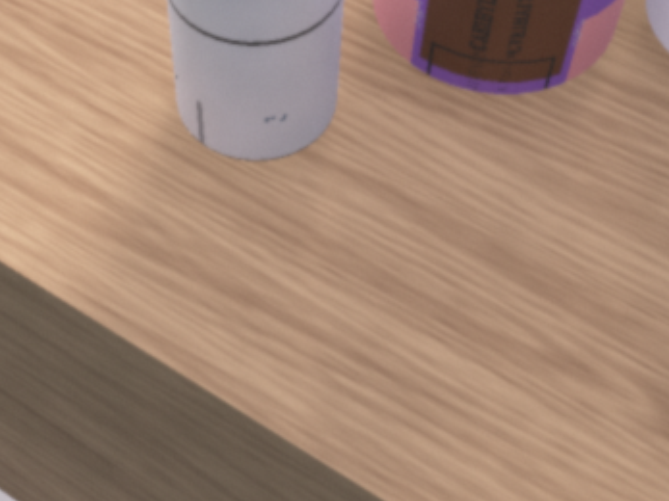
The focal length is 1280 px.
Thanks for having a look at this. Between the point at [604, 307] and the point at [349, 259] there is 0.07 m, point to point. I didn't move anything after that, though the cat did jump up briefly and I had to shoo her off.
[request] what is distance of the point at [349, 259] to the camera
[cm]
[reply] 36.2 cm.
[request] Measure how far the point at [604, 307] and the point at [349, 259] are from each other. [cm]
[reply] 7 cm.
